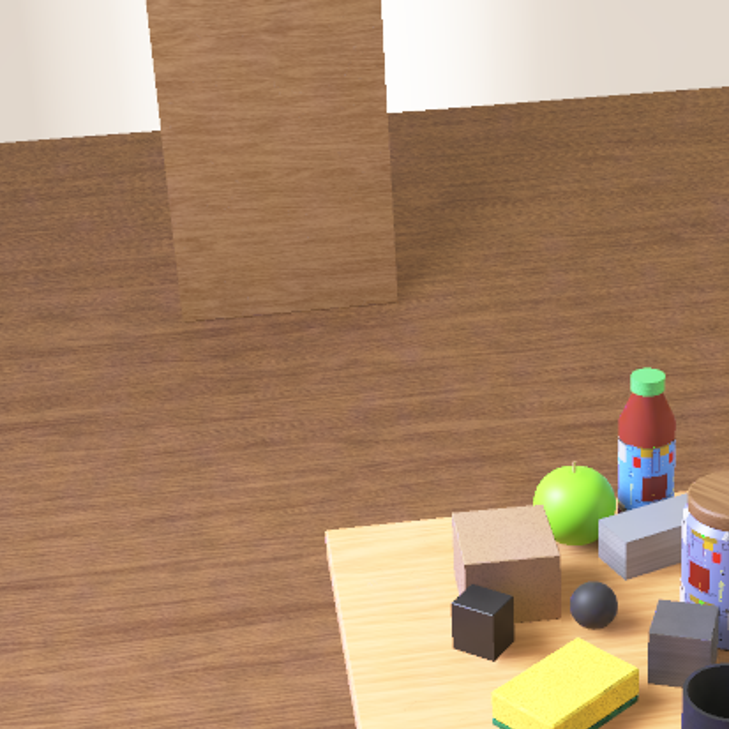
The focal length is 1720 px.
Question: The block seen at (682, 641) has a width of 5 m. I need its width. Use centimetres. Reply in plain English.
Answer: I think there's been a mix-up: it looks like 5 centimetres, not 5 m.

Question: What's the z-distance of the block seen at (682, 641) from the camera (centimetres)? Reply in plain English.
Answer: About 133 centimetres from the camera.

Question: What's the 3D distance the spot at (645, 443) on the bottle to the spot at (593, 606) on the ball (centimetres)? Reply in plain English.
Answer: Around 18 centimetres.

